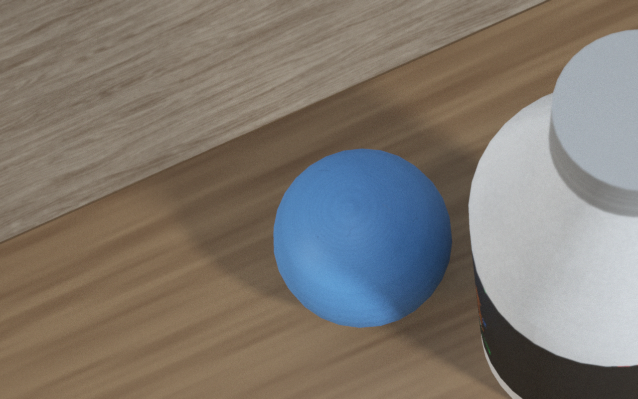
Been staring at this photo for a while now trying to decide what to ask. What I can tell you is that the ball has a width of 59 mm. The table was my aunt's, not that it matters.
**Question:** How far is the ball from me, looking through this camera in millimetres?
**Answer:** 304 mm.

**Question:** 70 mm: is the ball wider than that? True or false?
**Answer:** False.

